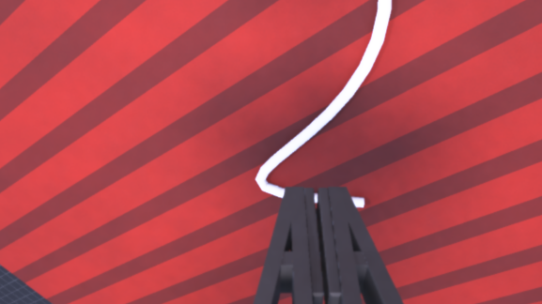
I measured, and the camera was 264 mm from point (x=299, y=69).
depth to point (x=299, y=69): 264 mm
